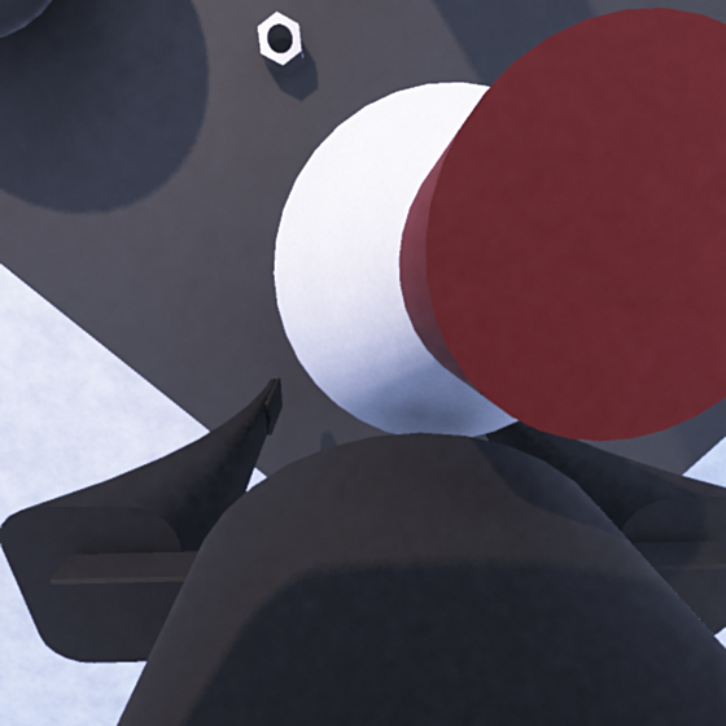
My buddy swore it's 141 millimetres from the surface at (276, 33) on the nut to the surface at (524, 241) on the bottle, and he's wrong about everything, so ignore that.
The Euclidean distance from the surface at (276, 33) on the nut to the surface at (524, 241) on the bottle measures 184 millimetres.
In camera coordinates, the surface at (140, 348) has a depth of 174 millimetres.
